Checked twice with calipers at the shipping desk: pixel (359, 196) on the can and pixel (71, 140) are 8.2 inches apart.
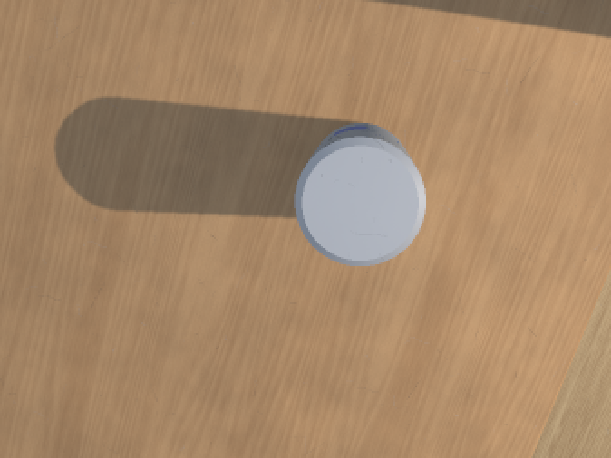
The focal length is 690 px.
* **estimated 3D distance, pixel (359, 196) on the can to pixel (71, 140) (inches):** 8.2
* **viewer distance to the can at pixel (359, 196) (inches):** 12.2
